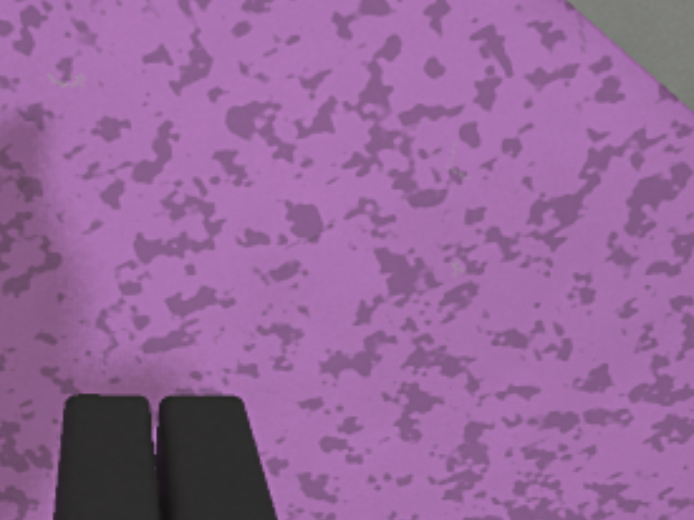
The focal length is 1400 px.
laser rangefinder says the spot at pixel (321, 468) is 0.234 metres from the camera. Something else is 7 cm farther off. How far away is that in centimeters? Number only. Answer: 30.4
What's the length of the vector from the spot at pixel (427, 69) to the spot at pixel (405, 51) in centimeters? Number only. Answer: 0.4
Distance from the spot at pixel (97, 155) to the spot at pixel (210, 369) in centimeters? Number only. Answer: 4.3
